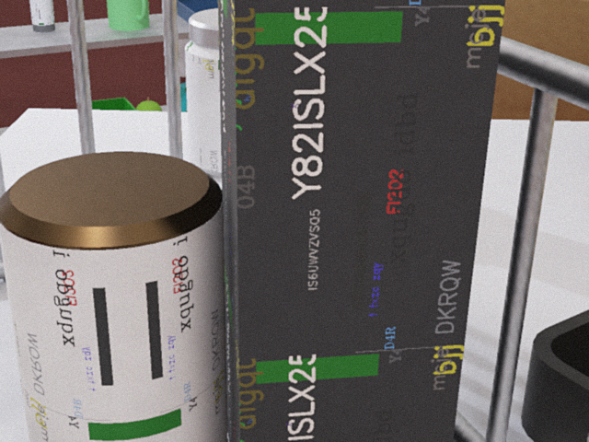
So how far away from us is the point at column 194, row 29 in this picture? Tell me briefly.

Roughly 55.1 centimeters from the viewpoint.

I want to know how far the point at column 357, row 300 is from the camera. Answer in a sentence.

I'd estimate 24.6 centimeters.

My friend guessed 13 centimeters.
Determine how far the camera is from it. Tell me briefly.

Around 24.6 centimeters.

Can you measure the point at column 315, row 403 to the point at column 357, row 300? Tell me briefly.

Just about 3.7 centimeters.

